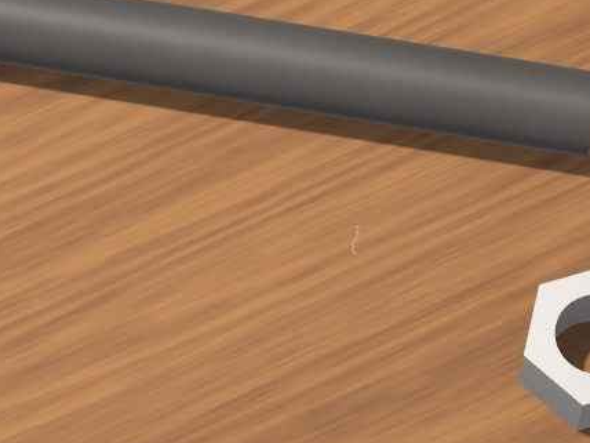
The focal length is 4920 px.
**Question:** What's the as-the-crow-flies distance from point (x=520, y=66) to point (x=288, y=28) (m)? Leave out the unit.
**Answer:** 0.07

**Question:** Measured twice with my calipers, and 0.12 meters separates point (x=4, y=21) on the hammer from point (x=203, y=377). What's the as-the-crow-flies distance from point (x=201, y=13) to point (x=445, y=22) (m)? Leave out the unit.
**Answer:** 0.08

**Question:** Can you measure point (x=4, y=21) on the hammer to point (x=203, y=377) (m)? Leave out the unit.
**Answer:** 0.12

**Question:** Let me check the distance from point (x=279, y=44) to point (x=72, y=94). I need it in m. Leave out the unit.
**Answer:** 0.07

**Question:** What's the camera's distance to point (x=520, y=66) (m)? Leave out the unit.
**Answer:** 1.44

